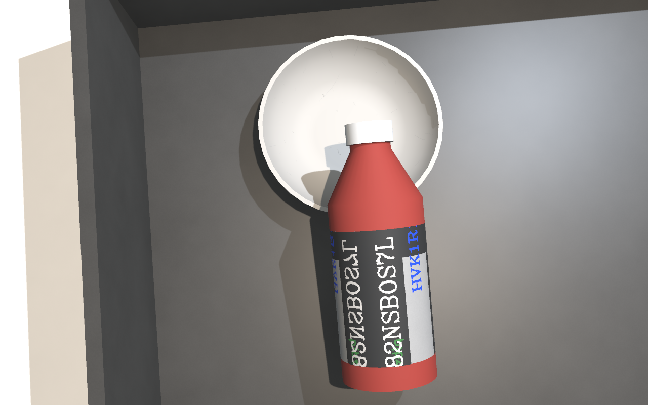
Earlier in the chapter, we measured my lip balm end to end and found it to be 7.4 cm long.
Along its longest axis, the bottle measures 16.3 cm.
